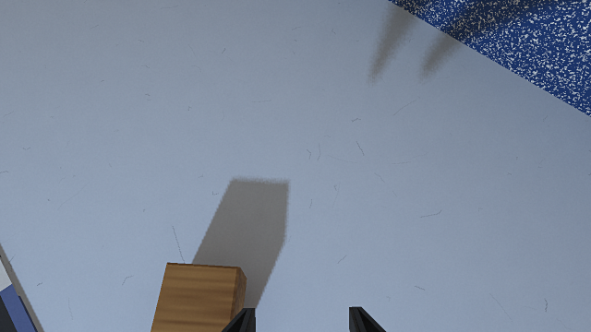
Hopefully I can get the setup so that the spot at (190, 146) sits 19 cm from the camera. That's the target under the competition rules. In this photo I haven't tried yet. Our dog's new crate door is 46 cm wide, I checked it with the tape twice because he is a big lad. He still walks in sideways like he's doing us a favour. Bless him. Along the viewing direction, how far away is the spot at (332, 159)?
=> 25.3 cm
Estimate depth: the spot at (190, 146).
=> 25.5 cm
